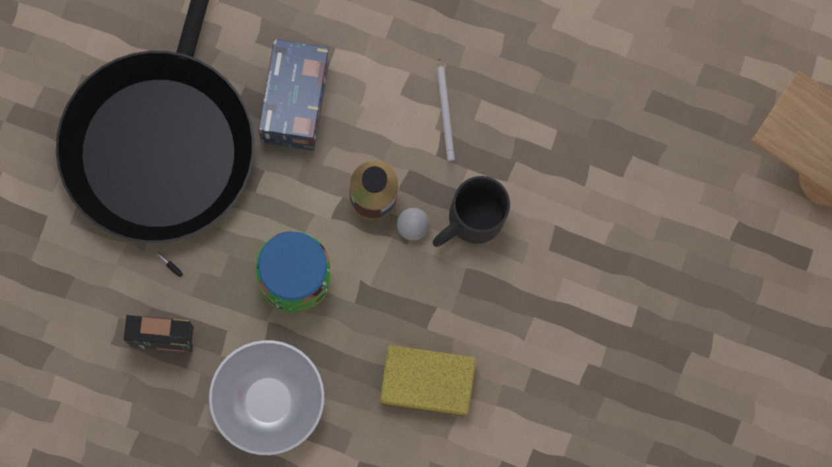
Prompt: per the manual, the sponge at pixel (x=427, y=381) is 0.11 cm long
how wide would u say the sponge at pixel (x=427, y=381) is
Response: about 0.07m

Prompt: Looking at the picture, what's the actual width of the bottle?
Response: about 0.06m

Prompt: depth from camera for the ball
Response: about 2.31m

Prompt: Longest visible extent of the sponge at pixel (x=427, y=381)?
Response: 0.11 cm can't be right. It looks like about 0.11m.

